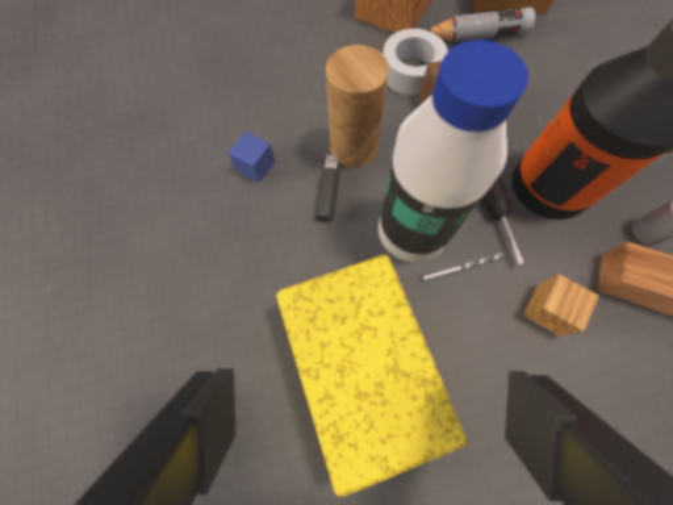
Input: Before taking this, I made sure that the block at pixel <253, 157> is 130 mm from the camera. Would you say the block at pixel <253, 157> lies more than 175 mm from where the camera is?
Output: no
